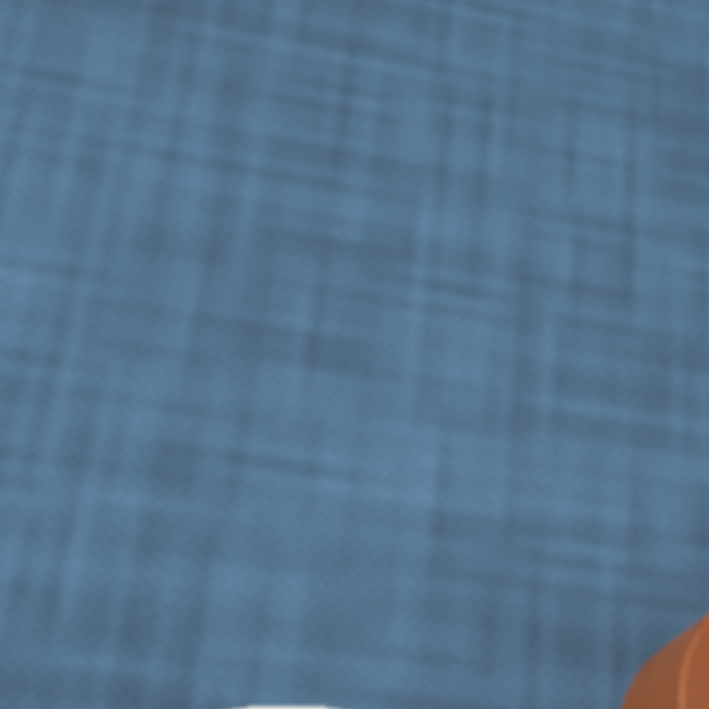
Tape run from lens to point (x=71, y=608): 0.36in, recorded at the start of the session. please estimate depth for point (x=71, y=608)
Roughly 6.9in. The 0.36in figure must have the wrong number or unit.
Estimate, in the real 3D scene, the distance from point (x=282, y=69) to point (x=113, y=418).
It comes to 2.7in.
